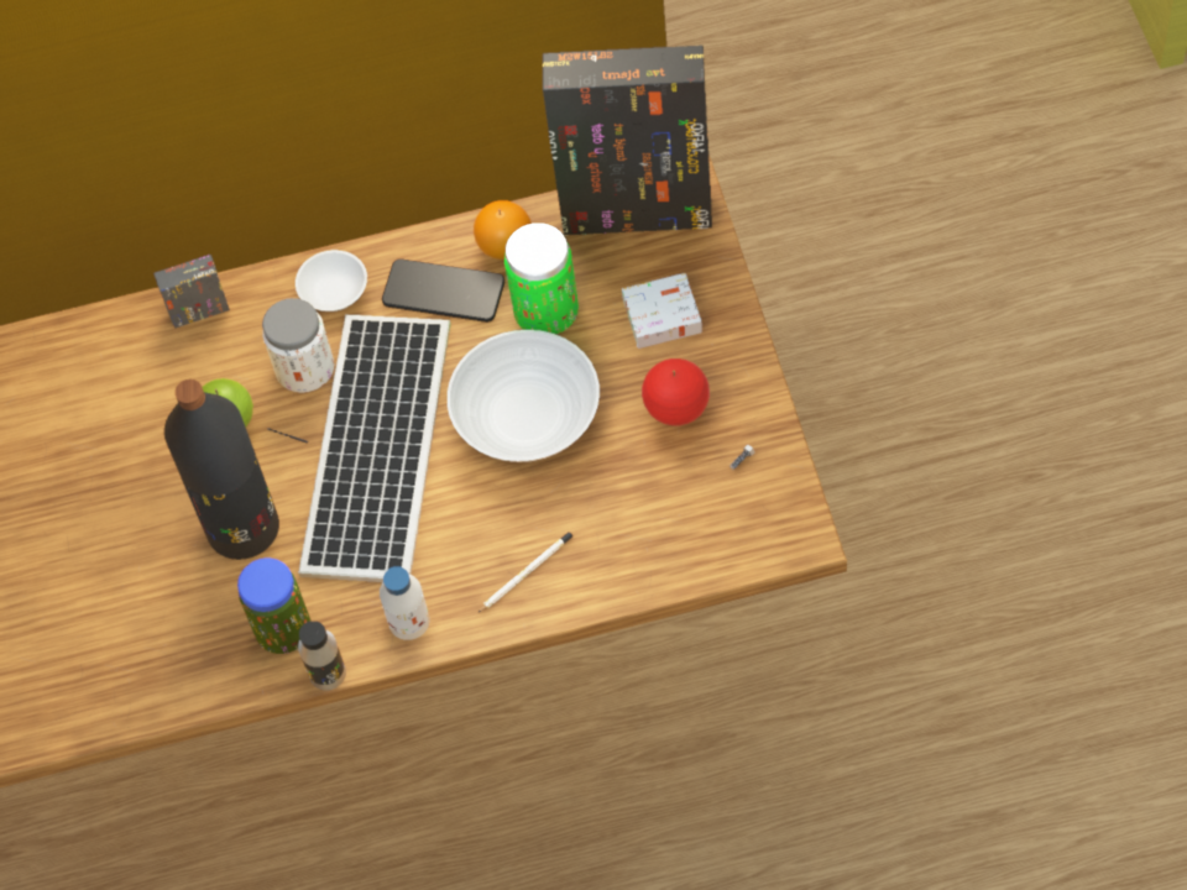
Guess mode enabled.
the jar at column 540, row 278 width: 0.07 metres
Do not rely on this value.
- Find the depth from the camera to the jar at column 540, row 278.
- 3.04 metres
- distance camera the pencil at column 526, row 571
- 2.98 metres
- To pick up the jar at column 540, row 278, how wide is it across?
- 0.08 metres
